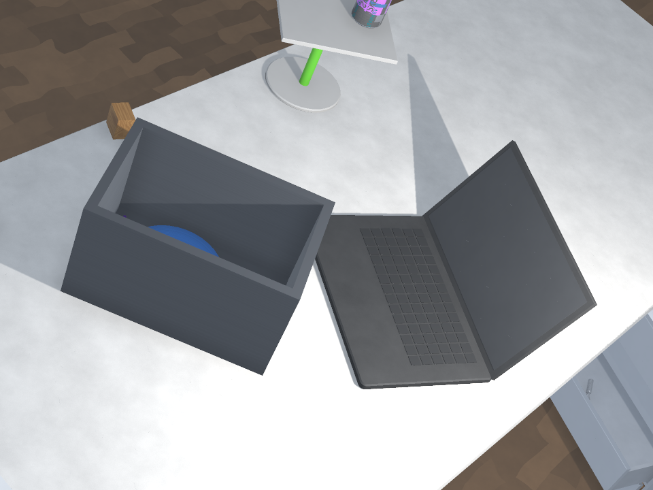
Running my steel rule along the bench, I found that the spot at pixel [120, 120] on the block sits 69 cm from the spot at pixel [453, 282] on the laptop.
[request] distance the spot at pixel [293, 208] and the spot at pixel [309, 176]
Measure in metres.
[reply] 0.33 metres
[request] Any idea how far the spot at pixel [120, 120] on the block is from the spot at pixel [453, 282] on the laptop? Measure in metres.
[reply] 0.69 metres
